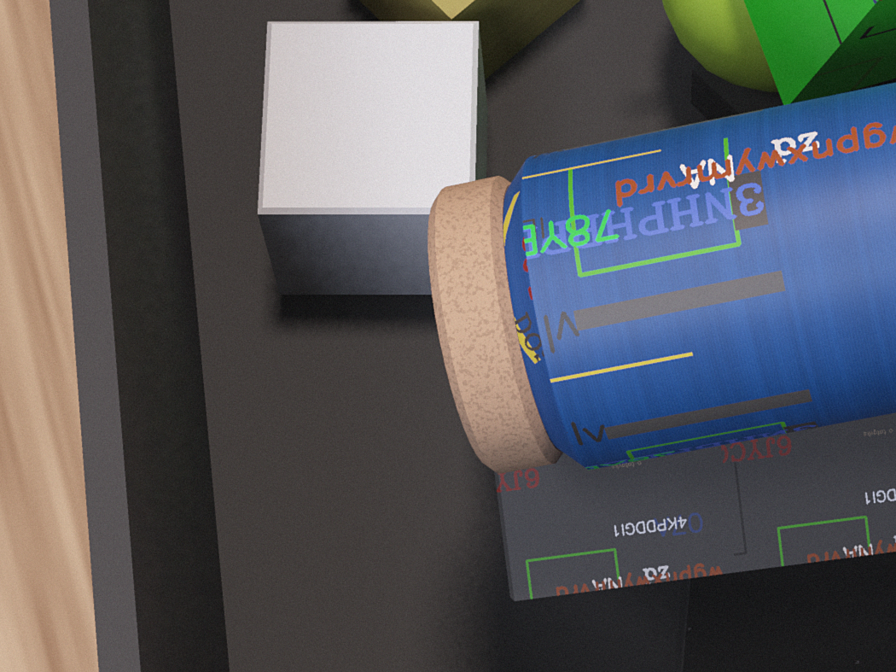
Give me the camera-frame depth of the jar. 58.1 centimetres
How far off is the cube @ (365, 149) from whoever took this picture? 73.5 centimetres
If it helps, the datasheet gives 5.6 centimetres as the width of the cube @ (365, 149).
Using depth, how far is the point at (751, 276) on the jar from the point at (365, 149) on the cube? 18 centimetres
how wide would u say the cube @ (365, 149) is 5.6 centimetres
